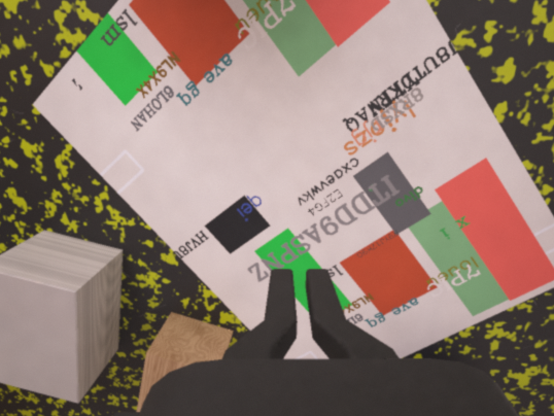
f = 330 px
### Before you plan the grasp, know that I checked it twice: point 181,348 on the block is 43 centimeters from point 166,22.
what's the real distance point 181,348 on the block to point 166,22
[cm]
43

